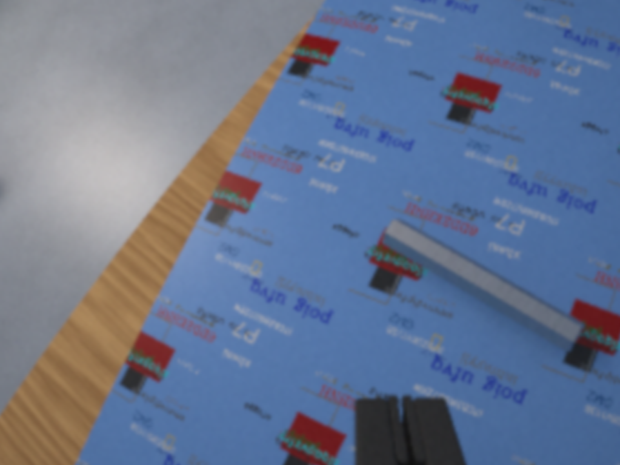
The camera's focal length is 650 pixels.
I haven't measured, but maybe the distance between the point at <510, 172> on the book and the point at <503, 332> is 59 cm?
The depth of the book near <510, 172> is 19.3 cm.
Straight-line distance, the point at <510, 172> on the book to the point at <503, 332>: 5 cm.
